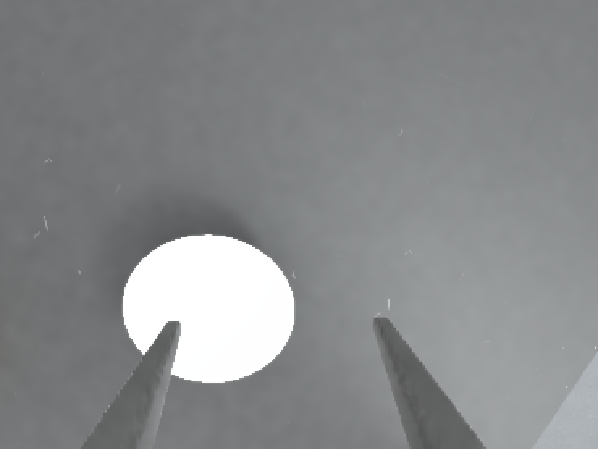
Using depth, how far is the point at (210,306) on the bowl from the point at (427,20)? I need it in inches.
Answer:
10.1
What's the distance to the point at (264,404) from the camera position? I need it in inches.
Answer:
14.4
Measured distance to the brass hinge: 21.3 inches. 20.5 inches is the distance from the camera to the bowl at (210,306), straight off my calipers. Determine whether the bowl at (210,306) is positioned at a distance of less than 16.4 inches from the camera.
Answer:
No.
